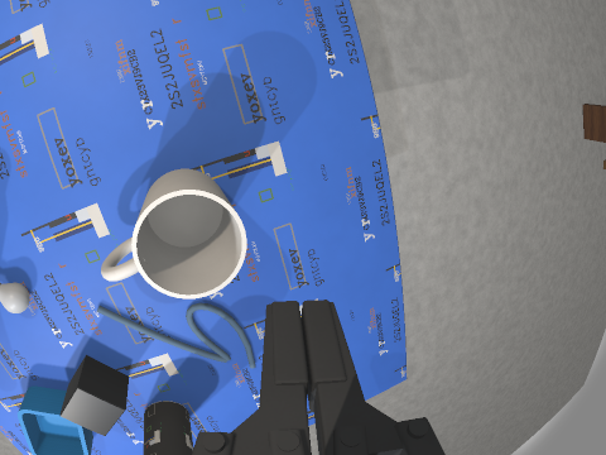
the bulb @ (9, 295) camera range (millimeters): 222
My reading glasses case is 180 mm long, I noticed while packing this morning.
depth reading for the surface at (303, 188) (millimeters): 317
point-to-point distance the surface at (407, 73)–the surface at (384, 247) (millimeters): 1220
